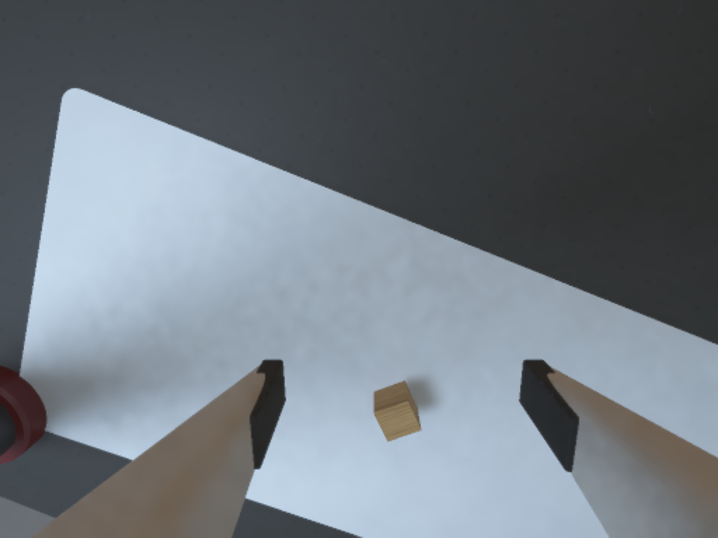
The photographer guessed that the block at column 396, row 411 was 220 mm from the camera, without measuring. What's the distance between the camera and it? 293 mm
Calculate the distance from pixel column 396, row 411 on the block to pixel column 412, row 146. 197 mm
